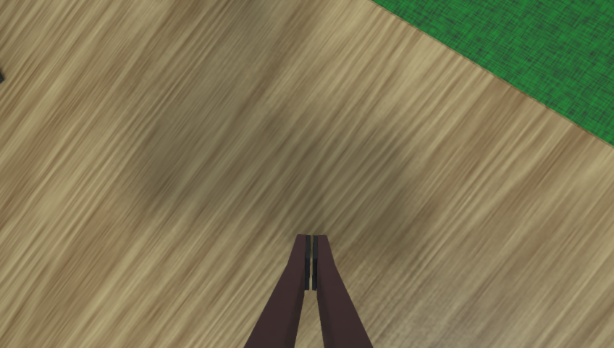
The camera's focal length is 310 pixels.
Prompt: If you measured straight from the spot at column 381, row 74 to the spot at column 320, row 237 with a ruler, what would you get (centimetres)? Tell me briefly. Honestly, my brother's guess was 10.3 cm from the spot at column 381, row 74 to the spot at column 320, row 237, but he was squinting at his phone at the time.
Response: My estimate is 7.4 cm.

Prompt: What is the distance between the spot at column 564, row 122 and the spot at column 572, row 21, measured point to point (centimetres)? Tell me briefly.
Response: I'd say 86.5 cm.

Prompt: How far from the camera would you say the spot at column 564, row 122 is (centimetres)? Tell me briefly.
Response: Roughly 12.1 cm from the viewpoint.

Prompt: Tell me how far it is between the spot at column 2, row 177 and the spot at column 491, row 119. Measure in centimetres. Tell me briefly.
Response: I get 23.6 cm.

